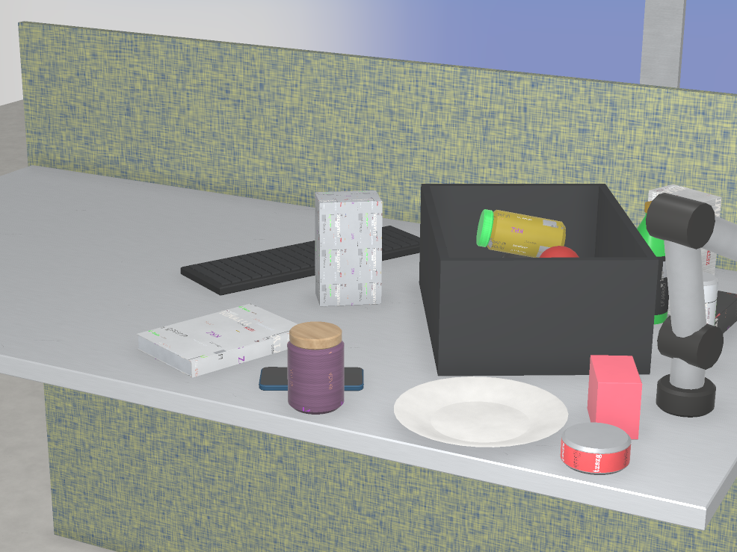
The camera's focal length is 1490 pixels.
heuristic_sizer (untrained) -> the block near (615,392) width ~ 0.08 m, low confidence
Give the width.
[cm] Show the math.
Distance from the camera ≈ 189.4 cm
Edge pixels: (588, 394), (640, 398)
Span in pixels = √((640 - 588)² + (398 - 394)²) = 52 px
Actual span = distance from the camera × span in pixels / focal length = 189.4 × 52 / 1490 = 6.6 cm
